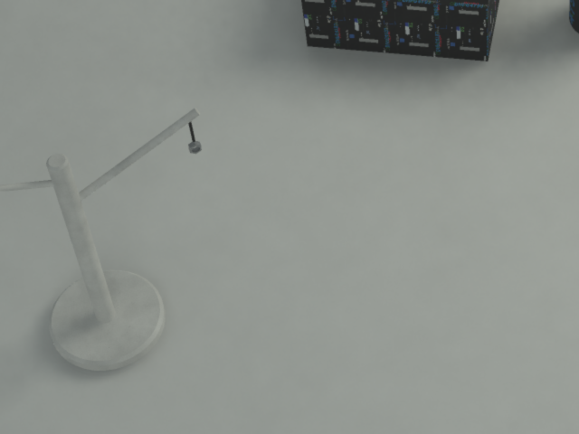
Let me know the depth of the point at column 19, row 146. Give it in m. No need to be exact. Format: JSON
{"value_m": 1.7}
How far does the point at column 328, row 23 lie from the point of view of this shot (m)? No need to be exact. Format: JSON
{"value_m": 1.7}
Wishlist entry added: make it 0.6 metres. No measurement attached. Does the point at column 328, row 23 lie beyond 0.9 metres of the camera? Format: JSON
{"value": true}
